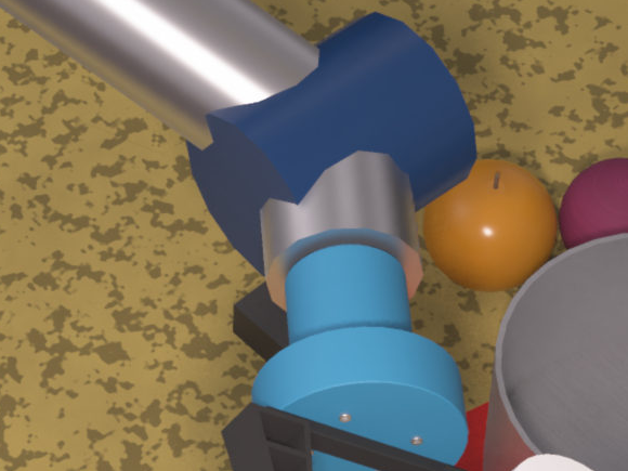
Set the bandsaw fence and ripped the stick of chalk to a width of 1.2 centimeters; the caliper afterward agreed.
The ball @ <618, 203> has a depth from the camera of 143.3 centimeters.
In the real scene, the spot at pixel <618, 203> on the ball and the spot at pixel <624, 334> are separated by 7.1 centimeters, point to point.
